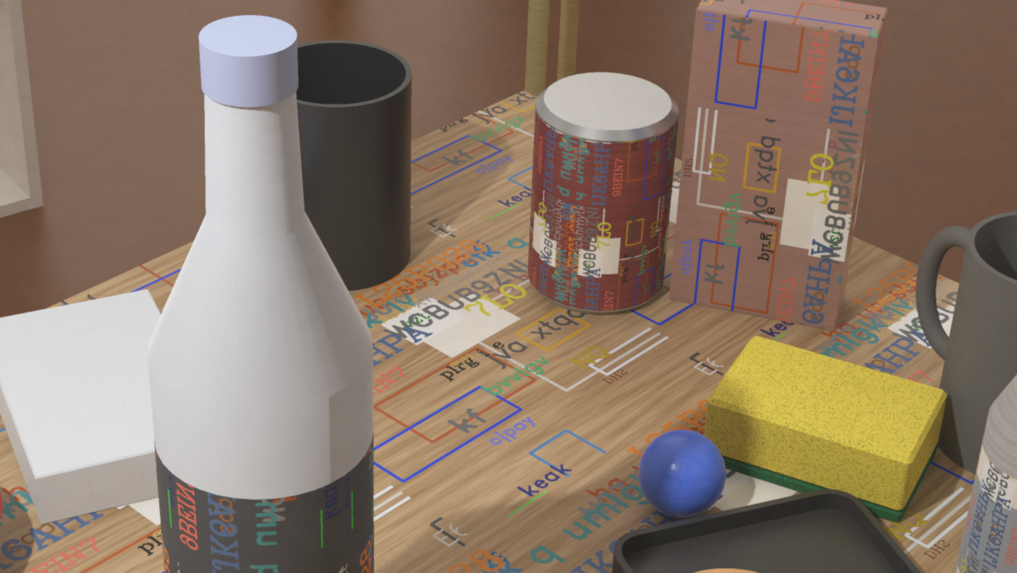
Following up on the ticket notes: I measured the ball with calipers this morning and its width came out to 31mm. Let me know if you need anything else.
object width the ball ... 31mm
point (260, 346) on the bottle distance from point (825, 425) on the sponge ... 275mm
